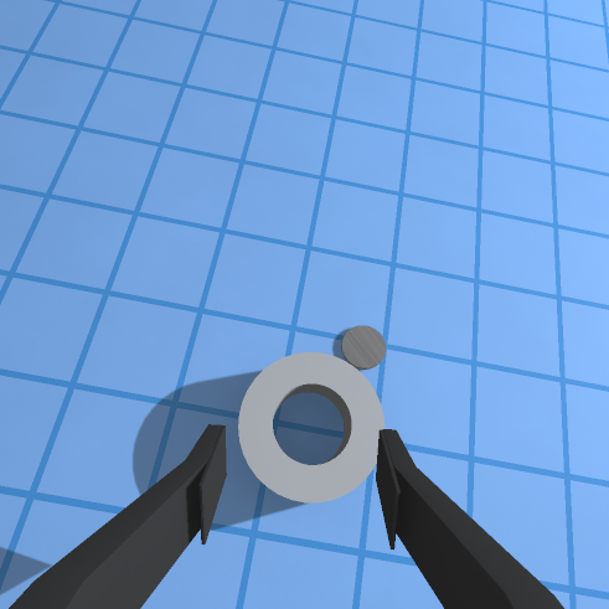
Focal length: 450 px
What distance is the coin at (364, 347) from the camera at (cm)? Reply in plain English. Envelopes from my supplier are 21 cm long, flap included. It's roughly 21 cm from the lens.
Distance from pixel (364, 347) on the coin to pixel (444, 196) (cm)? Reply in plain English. It's about 10.3 cm.
